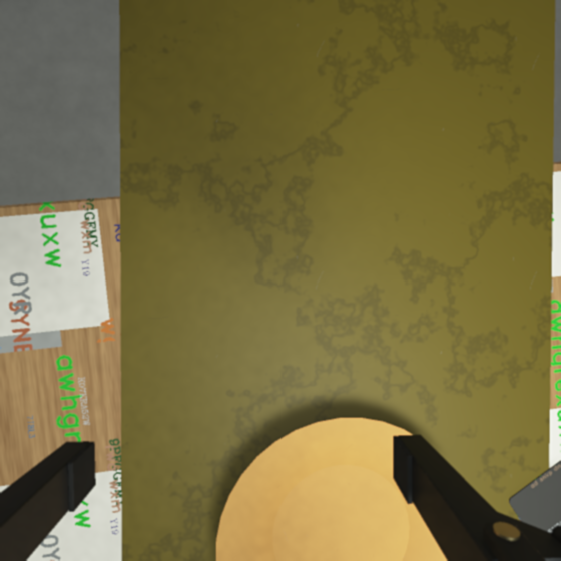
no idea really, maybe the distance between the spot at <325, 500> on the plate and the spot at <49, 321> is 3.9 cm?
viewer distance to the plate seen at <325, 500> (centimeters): 25.4
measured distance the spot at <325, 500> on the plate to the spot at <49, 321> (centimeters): 21.2
